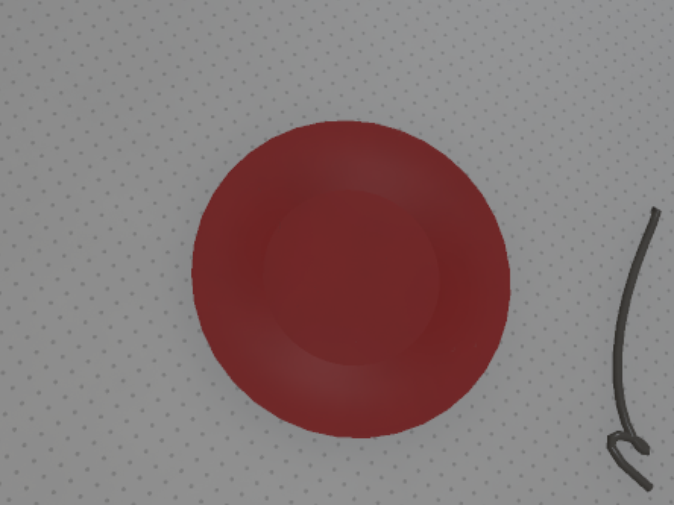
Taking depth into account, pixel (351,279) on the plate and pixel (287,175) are 79 mm apart.
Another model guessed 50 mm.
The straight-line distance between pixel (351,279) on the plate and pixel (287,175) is 79 mm.
